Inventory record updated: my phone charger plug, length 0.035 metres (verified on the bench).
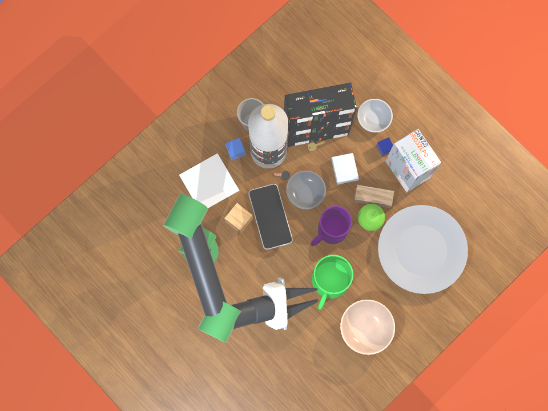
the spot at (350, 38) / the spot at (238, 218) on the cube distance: 0.55 metres.
